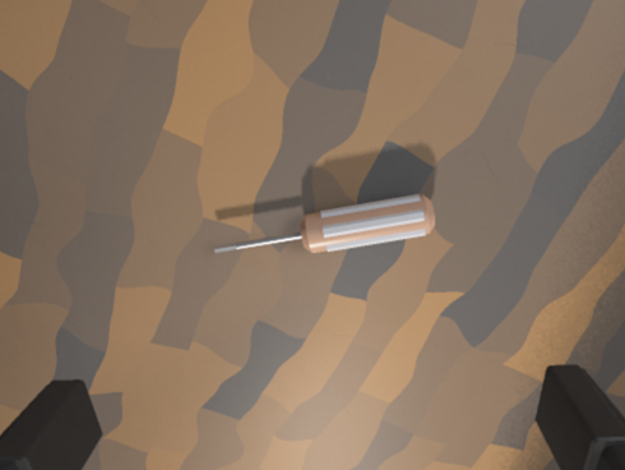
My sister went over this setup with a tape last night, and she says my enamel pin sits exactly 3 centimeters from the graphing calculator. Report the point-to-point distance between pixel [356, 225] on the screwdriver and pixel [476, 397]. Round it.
14 centimeters

